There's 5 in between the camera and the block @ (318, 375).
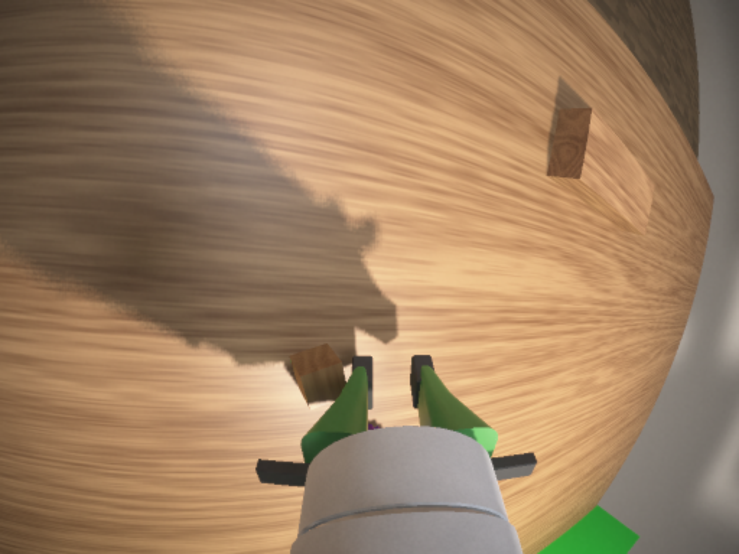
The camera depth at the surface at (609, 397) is 13 in.
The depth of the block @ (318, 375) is 5 in.
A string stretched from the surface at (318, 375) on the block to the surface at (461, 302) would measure 3 in.
